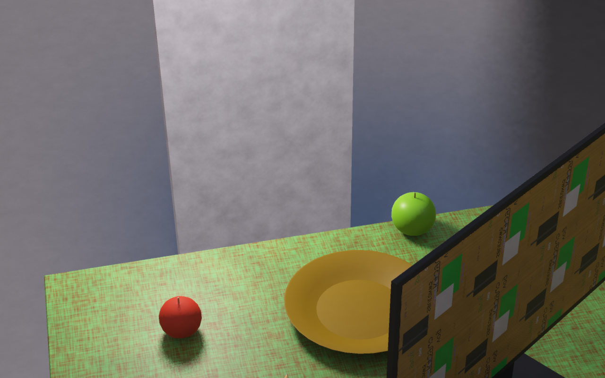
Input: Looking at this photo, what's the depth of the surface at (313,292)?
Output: 1.72 m
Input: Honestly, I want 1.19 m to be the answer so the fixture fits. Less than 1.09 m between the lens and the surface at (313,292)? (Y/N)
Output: N
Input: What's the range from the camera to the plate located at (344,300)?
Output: 1.71 m
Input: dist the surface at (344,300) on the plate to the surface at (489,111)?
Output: 2.29 m
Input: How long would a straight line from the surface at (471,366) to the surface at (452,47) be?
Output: 2.99 m
